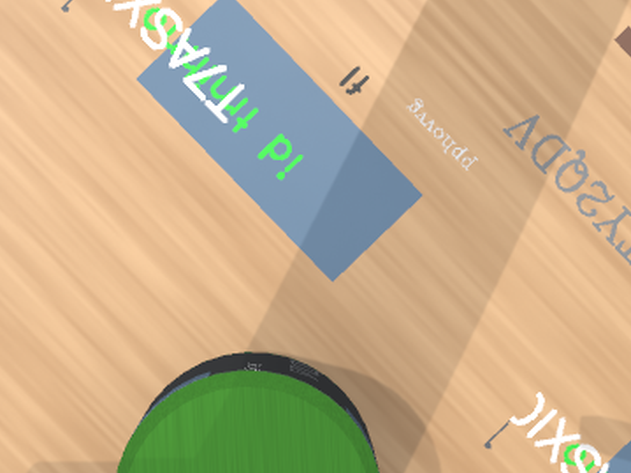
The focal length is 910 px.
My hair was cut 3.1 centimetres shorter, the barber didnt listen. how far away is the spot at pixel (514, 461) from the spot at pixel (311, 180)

12.1 centimetres

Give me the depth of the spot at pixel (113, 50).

30.9 centimetres

